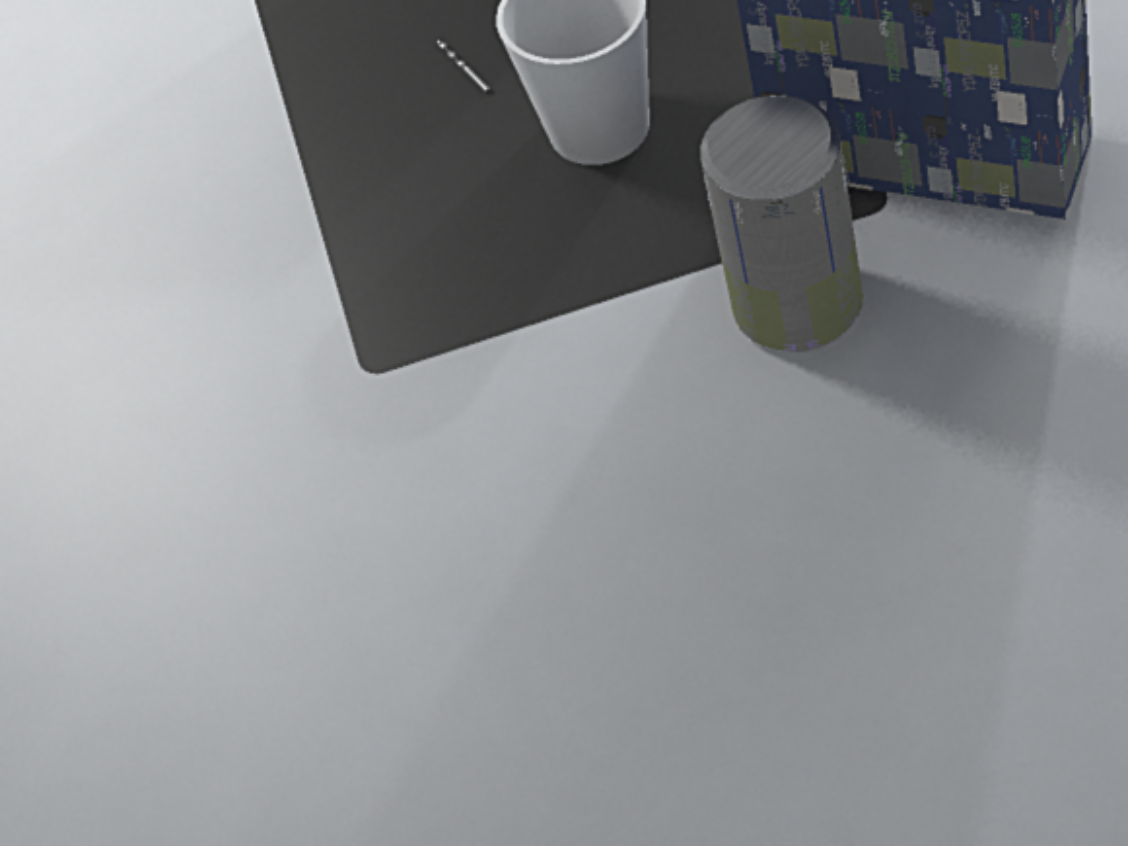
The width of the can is 0.06 m.
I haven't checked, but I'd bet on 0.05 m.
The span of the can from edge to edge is 0.06 m.
